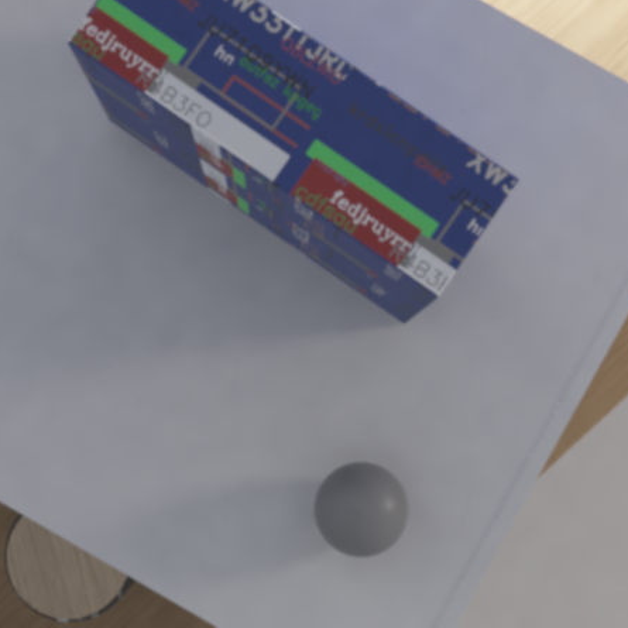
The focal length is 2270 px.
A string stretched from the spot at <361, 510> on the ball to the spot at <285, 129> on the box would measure 0.23 m.
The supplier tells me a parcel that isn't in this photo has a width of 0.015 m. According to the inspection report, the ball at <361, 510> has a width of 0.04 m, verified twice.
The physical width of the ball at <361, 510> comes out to 0.04 m.
